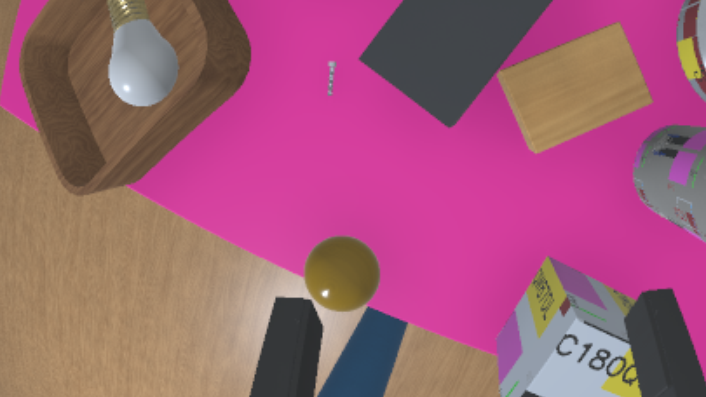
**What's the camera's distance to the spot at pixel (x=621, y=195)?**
0.22 m or so.

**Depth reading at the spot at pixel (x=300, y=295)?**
Looks like 1.164 m.

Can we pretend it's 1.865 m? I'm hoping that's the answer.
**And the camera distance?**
About 1.164 m from the camera.

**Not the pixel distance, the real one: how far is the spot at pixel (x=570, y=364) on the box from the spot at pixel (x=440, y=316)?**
I get 0.106 m.

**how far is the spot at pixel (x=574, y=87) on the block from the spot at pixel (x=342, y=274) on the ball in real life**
That's roughly 0.148 m.

